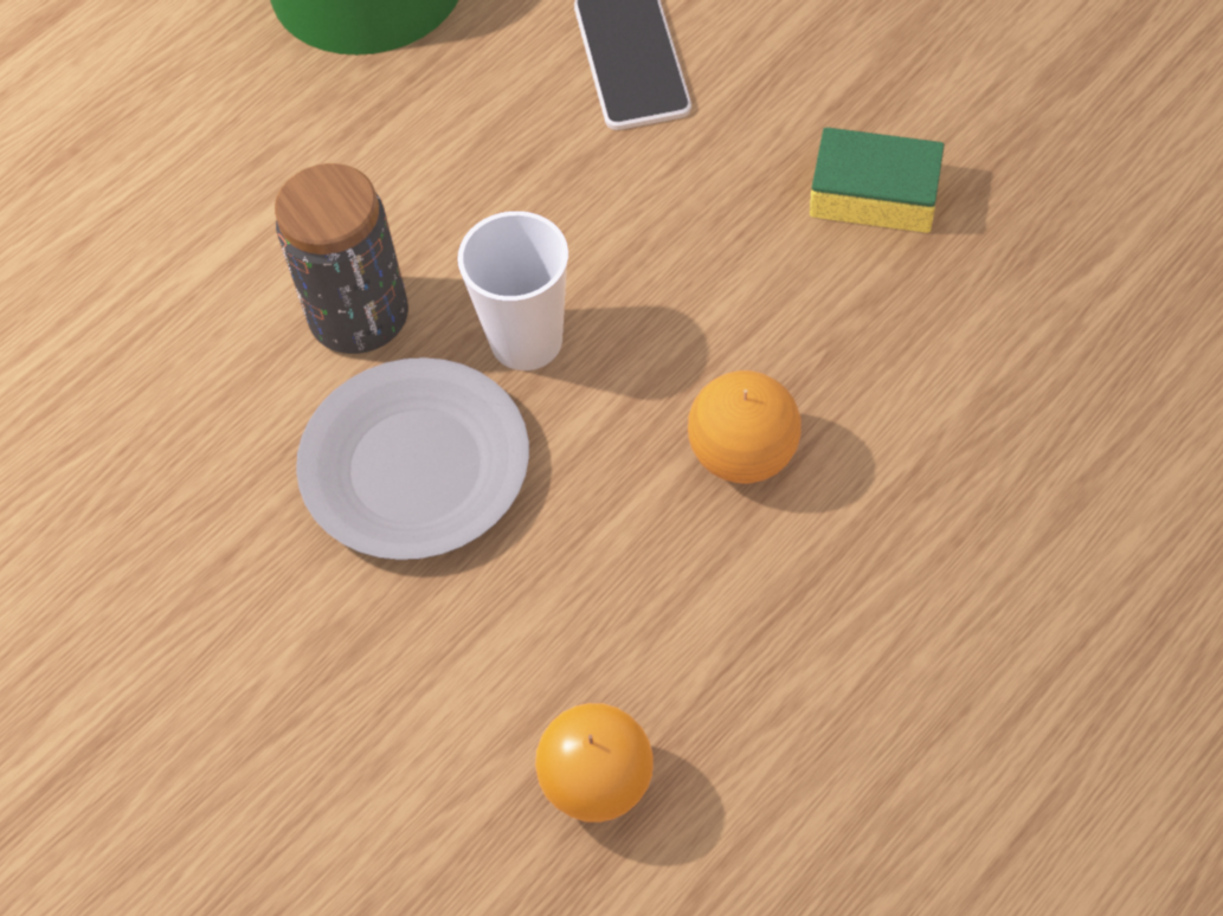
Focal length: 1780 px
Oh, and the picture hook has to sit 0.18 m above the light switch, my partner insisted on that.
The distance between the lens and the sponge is 1.32 m.
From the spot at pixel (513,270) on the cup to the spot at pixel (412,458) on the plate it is 0.15 m.
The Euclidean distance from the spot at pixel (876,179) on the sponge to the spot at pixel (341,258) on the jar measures 0.4 m.
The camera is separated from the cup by 1.28 m.
